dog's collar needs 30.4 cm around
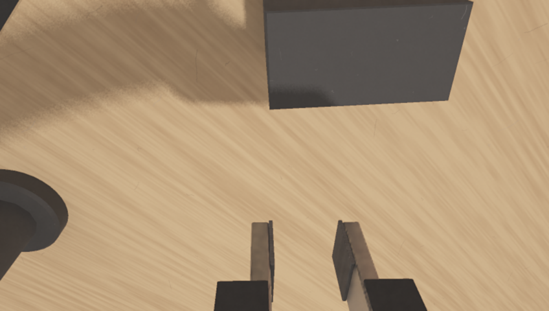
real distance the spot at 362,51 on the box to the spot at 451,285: 38.7 cm.
